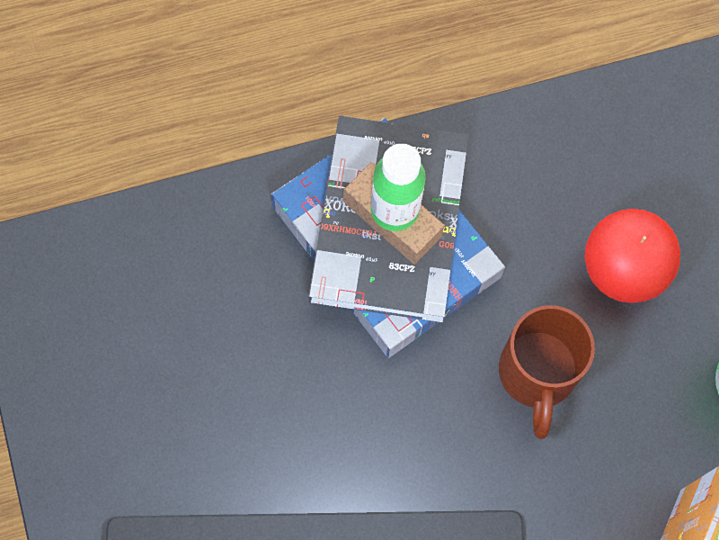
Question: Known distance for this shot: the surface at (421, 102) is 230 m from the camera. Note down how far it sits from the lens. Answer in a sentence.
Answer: 230 m can't be right. It looks like about 230 centimeters.

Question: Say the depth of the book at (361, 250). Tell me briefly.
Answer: Maybe 120 centimeters.

